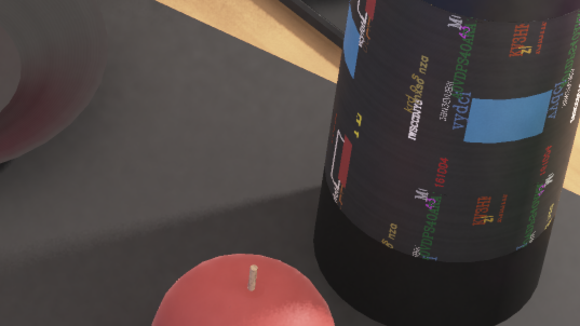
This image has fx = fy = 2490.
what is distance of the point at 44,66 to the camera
990 millimeters
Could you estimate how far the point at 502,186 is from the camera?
869 millimeters
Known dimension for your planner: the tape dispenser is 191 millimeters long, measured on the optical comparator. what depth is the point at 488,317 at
921 millimeters
